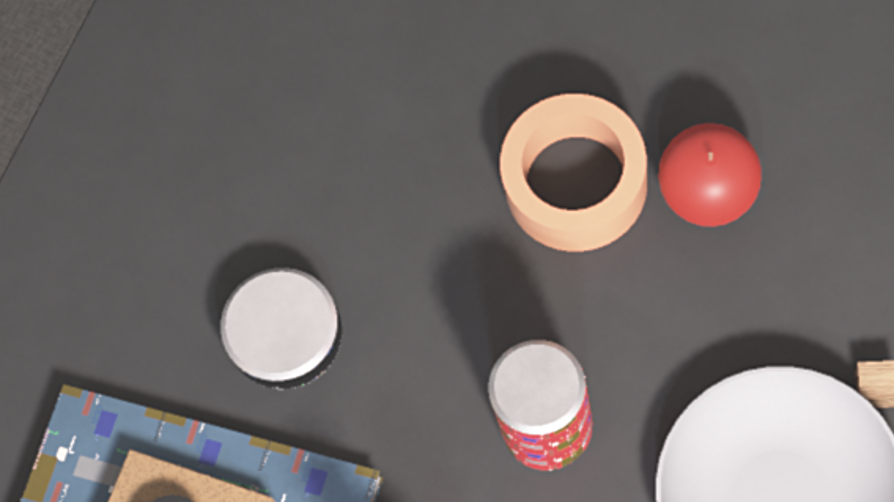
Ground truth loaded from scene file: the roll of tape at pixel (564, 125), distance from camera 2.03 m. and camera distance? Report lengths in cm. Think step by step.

Depth = 203.0 cm (given)
No estimate is needed, so the answer is 203.0 cm.
